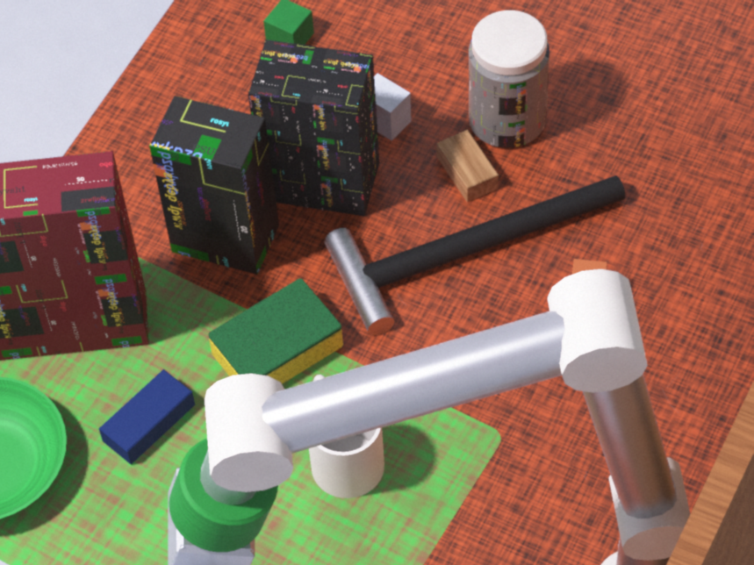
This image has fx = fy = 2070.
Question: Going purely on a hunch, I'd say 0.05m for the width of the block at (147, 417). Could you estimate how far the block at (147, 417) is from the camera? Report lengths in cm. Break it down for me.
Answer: Real span ~ 4.4 cm
Endpoints: (130, 398), (163, 434)
Apparent span = sqrt((163 - 130)**2 + (434 - 398)**2) = 49 px
Depth = focal length * real span / apparent span = 2070 * 4.4 / 49 = 185.9 cm
